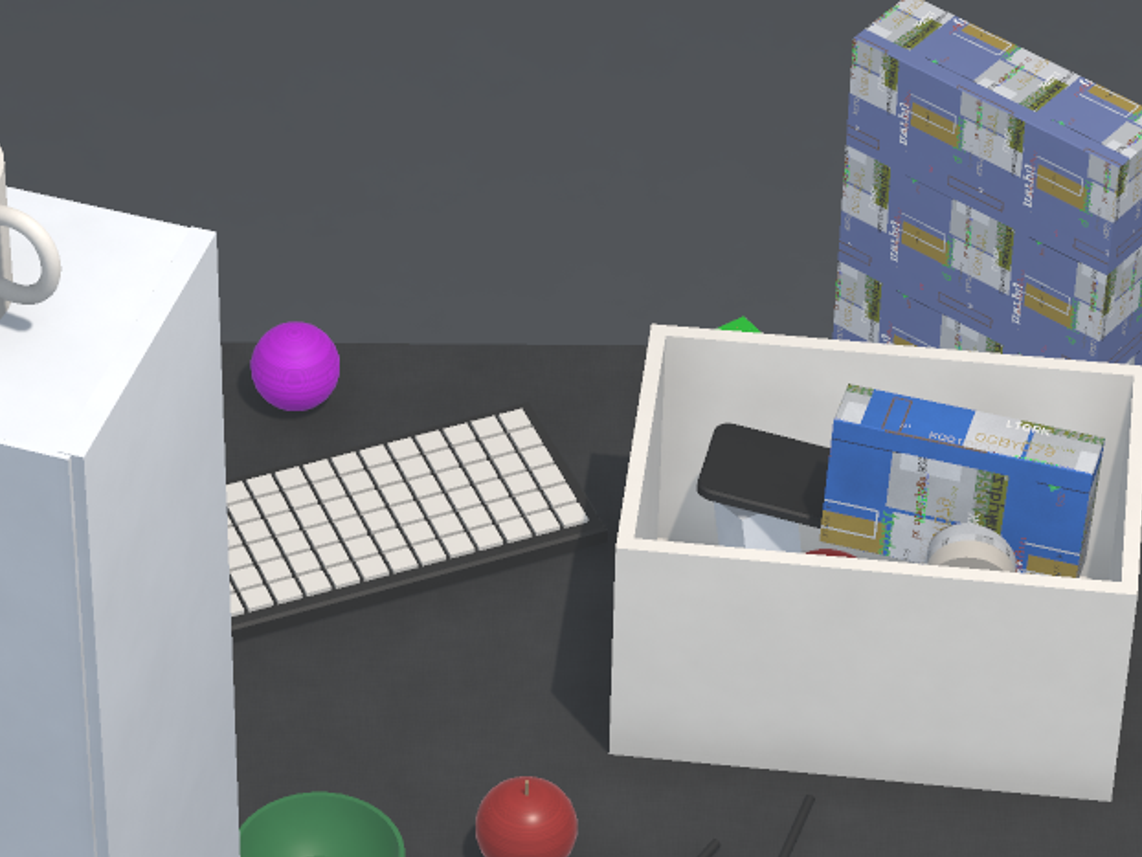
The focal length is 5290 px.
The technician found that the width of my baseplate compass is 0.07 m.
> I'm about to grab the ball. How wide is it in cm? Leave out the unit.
6
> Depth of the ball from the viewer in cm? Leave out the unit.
336
